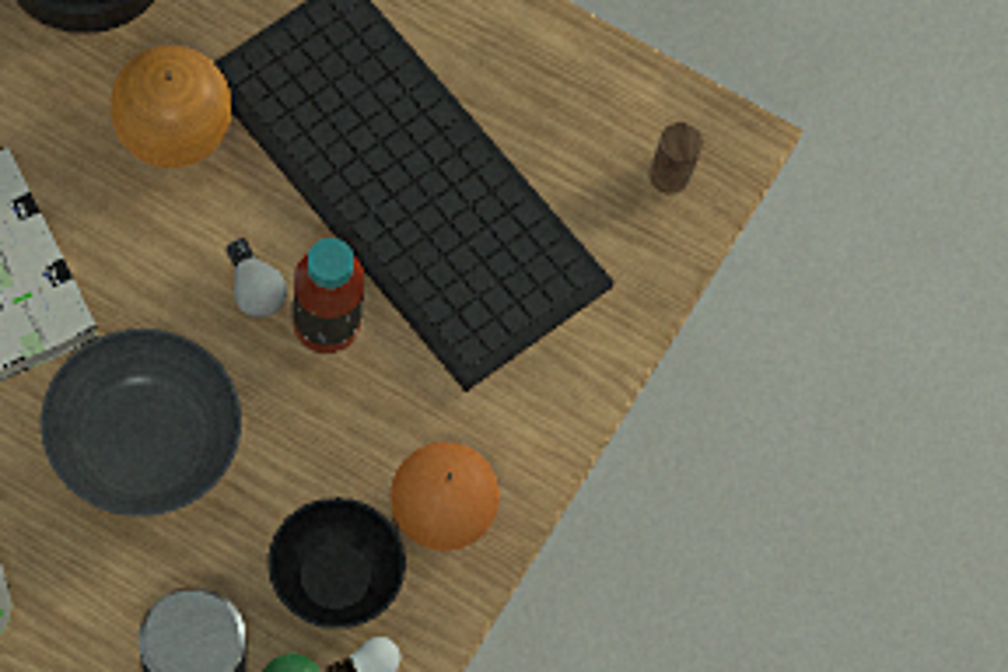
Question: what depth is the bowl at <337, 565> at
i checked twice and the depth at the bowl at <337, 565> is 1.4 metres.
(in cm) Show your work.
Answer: Depth ~ 140.0 cm (your figure)
So the depth is 140.0 cm.
